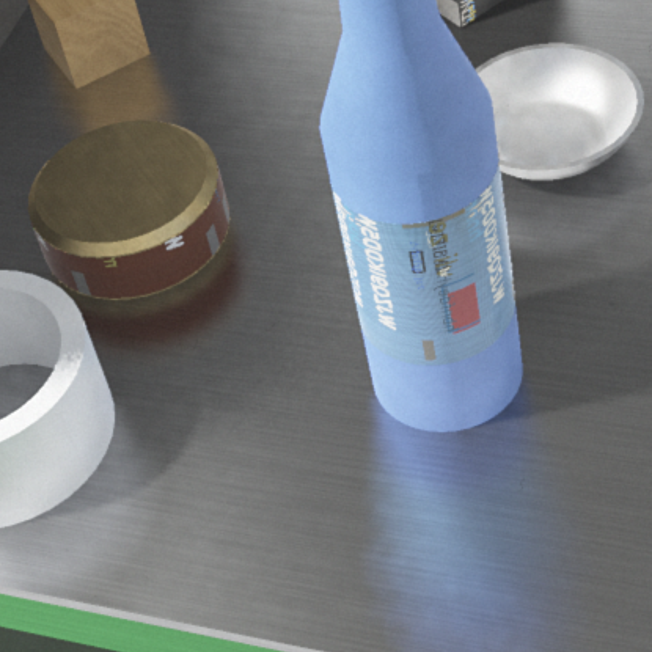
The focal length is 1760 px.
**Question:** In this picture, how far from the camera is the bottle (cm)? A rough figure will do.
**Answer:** Around 58 cm

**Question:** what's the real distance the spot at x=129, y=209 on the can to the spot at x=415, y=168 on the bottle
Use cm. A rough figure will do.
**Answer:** Around 20 cm

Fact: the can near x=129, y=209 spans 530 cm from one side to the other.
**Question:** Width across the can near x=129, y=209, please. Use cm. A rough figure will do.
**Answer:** 530 cm can't be right. It looks like about 8 cm.

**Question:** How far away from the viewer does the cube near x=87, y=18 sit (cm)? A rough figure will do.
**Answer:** Around 85 cm

